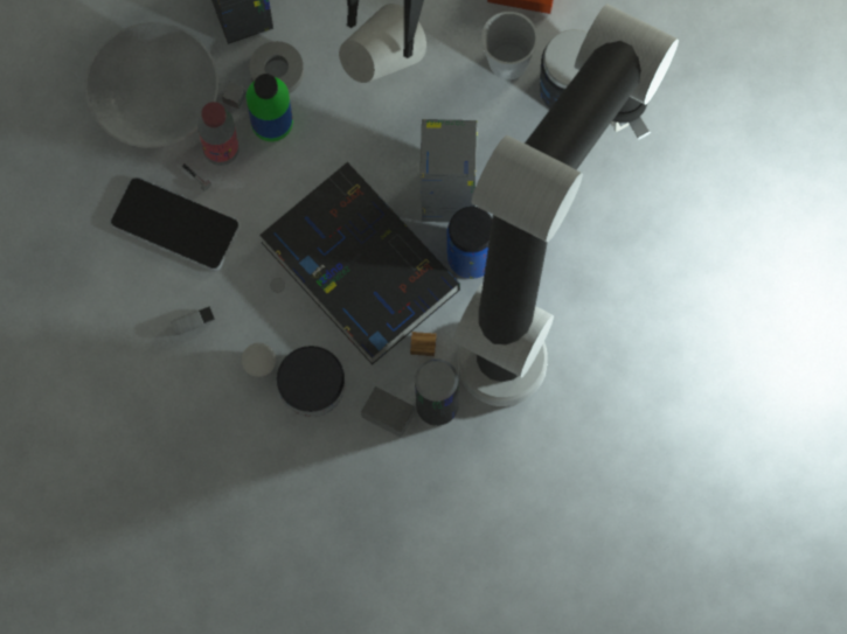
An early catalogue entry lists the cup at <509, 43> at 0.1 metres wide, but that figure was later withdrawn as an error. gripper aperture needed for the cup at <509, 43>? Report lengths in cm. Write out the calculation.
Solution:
Depth ≈ 431.7 cm
Edges: (483, 45), (535, 45)
Span in the image = 535 − 483 = 52 px
Focal length ≈ 3360 px
Physical span = depth × span in the image / focal length = 431.7 × 52 / 3360 = 6.7 cm
